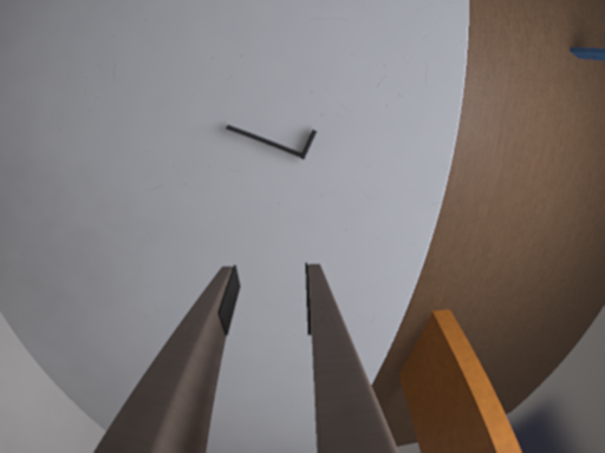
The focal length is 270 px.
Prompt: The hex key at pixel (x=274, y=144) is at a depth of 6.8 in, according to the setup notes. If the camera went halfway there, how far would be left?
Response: That comes to 3.4 in.

